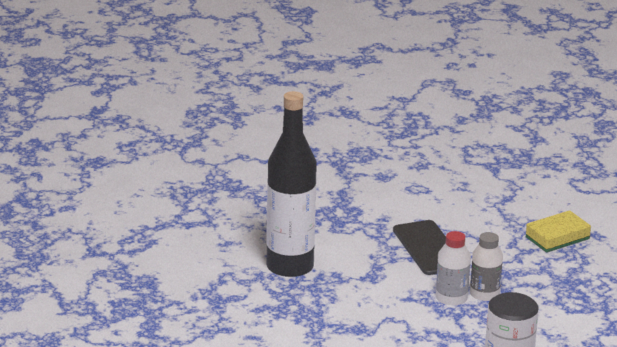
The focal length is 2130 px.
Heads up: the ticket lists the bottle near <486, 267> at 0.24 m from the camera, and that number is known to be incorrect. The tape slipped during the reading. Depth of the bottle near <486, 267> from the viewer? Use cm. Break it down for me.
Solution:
Physical span ≈ 11.0 cm
Endpoints: (484, 300), (489, 232)
Span in the image = √((489 − 484)² + (300 − 232)²) = 68 px
Depth = focal length × physical span / span in the image = 2130 × 11.0 / 68 = 344.6 cm
